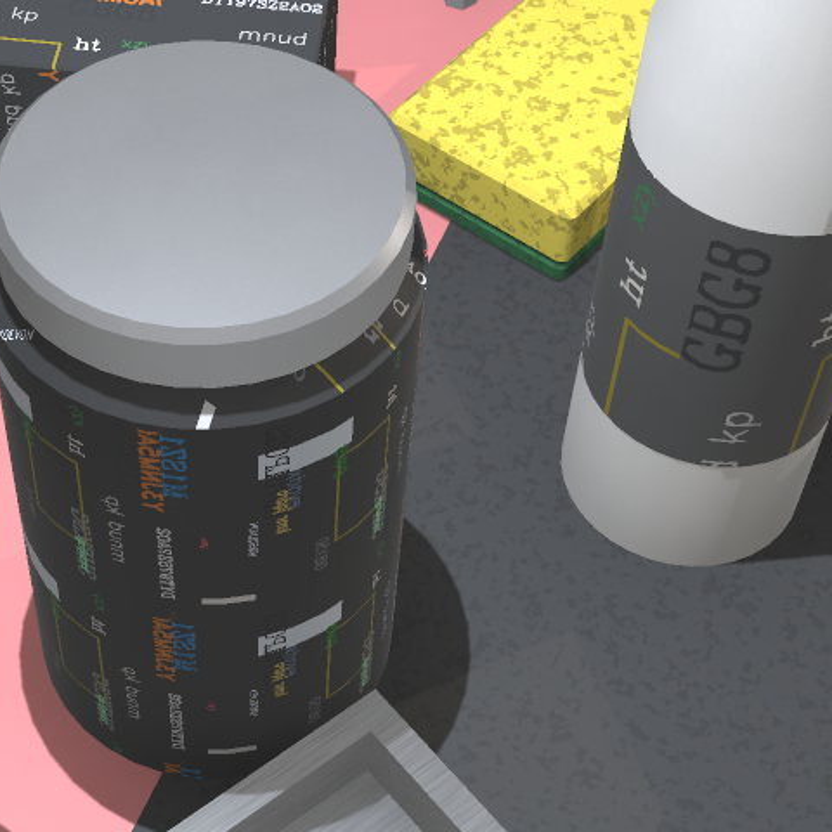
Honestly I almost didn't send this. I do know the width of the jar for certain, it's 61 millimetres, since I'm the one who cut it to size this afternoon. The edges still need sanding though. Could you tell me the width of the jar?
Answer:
61 millimetres
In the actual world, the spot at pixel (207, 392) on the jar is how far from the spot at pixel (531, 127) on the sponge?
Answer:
approx. 181 millimetres
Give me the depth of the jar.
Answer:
approx. 256 millimetres
